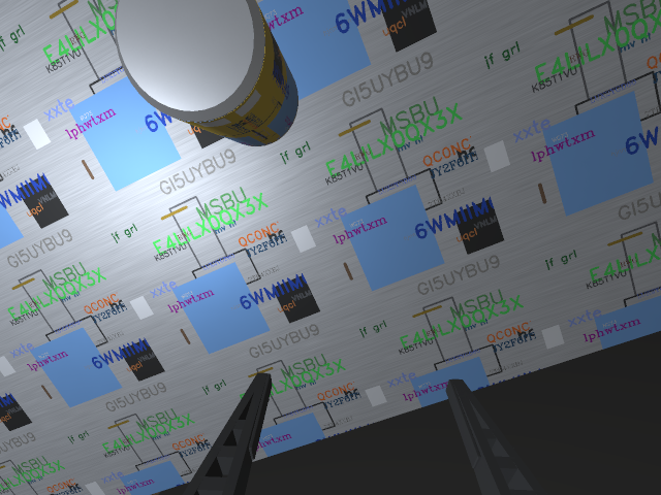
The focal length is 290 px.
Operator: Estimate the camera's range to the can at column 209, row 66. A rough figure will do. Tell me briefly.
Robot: Close to 14 cm.
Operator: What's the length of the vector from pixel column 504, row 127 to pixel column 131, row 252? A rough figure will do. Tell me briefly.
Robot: About 35 cm, straight-line.
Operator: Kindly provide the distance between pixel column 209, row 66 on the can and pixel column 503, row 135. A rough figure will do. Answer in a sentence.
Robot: I get 23 cm.
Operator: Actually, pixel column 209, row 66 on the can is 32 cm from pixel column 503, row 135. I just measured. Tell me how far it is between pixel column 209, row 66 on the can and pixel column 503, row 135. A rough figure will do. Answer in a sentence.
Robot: It's 32 cm, as stated.
